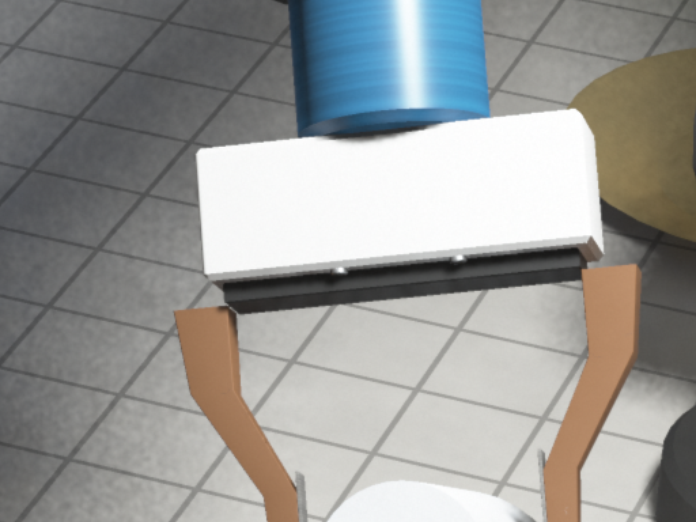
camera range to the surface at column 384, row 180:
128 cm.
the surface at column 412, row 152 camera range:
128 cm.
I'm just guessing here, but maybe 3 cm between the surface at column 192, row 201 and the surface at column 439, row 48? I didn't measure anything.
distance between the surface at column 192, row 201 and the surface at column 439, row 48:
68 cm.
